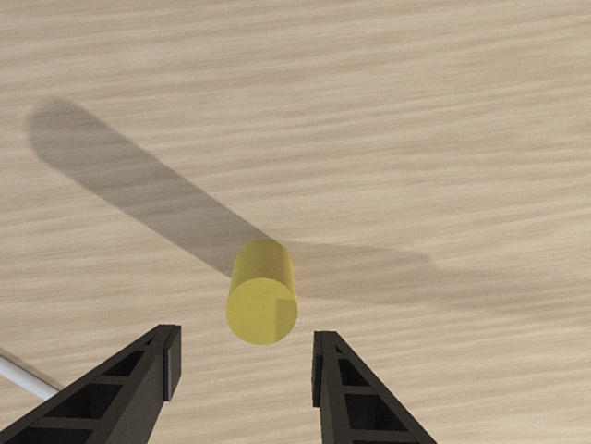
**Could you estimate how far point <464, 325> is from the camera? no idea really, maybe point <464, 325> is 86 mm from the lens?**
Along the camera's viewing axis, point <464, 325> is 225 mm out.

